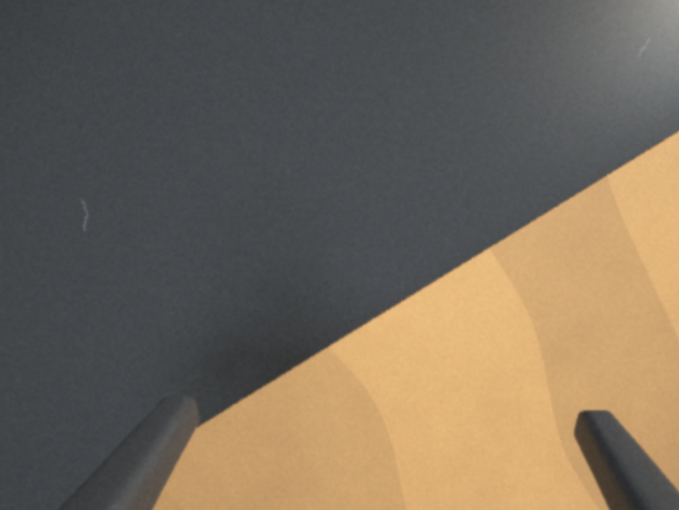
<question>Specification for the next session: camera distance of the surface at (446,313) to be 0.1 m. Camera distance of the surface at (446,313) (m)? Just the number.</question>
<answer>0.143</answer>
